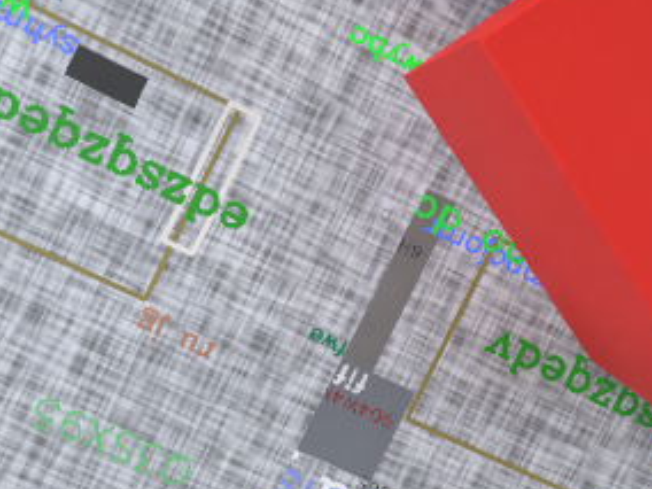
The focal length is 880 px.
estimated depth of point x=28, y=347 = 0.249 metres
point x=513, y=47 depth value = 0.148 metres
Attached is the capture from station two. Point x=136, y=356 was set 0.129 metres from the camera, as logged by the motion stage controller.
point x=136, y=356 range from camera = 0.129 metres
